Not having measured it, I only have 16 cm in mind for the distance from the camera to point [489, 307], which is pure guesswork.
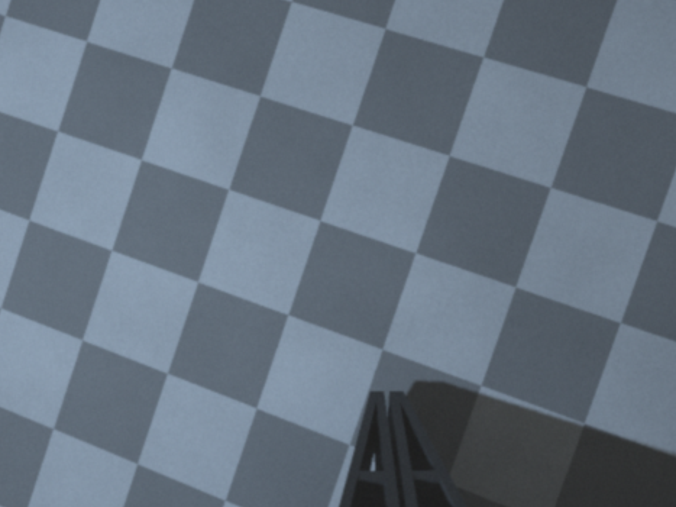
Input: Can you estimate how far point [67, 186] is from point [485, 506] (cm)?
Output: Measured in 3D, the distance from point [485, 506] to point [67, 186] is 11.8 cm.
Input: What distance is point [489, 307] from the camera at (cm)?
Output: The camera sees point [489, 307] at a depth of 11.6 cm.
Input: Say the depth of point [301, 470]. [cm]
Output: In camera coordinates, point [301, 470] has a depth of 12.1 cm.
